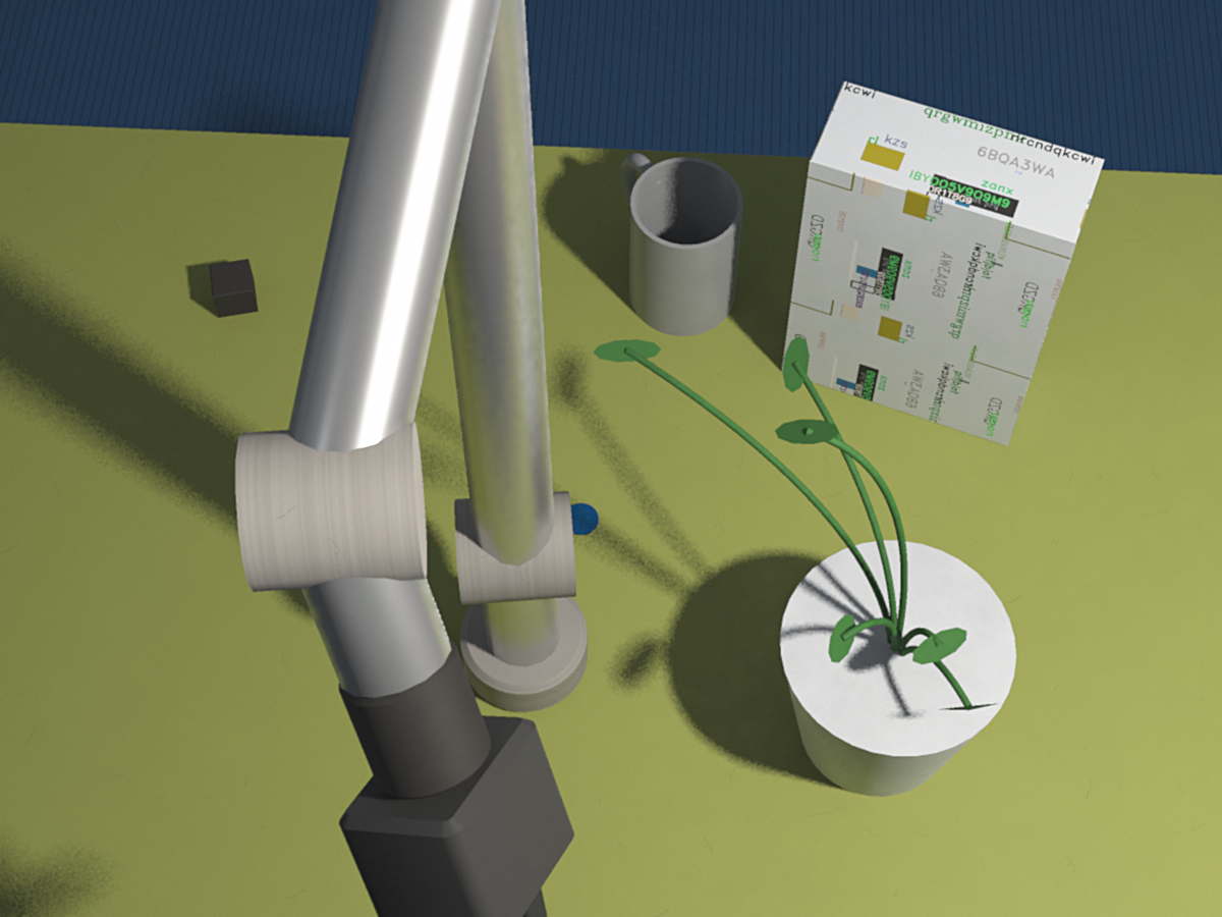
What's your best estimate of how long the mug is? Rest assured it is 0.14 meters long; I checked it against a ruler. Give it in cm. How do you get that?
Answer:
Real size ≈ 14.0 cm (your figure)
So the length is 14.0 cm.
